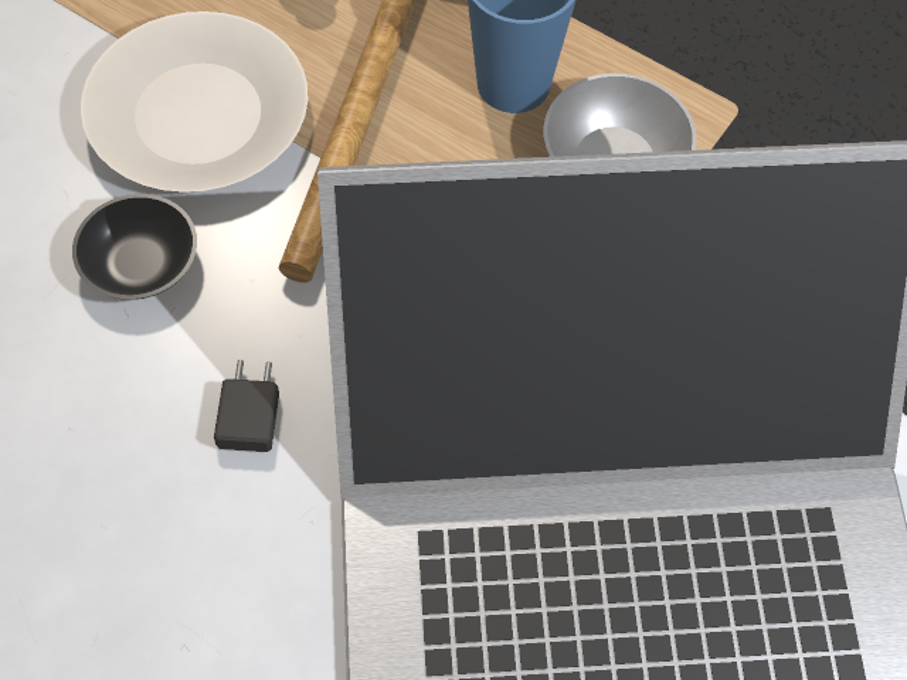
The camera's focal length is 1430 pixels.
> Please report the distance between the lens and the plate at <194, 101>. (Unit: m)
1.063
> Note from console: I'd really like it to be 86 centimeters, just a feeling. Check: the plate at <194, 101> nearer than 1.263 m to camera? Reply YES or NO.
YES.
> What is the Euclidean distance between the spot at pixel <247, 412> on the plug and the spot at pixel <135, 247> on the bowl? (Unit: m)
0.163
